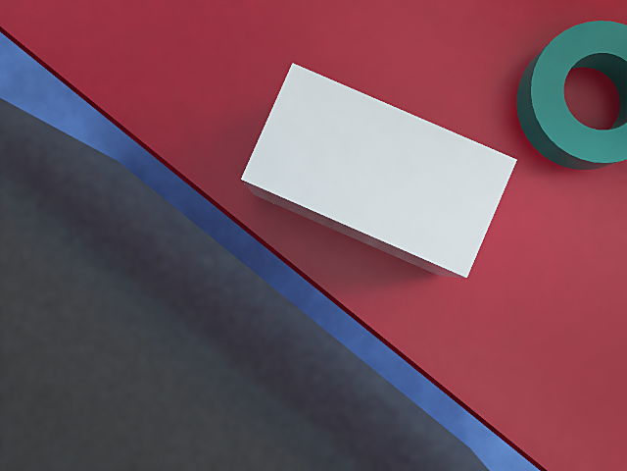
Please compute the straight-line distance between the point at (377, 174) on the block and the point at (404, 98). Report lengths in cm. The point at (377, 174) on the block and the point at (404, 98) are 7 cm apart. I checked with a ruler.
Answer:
The point at (377, 174) on the block and the point at (404, 98) are 7 cm apart.
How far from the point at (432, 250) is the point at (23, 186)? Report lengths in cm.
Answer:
The segment joining the point at (23, 186) and the point at (432, 250) has a length of 23.8 cm.
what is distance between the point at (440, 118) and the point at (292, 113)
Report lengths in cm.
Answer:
From the point at (440, 118) to the point at (292, 113) it is 8.5 cm.
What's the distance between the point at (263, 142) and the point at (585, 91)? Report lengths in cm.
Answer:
From the point at (263, 142) to the point at (585, 91) it is 15.8 cm.
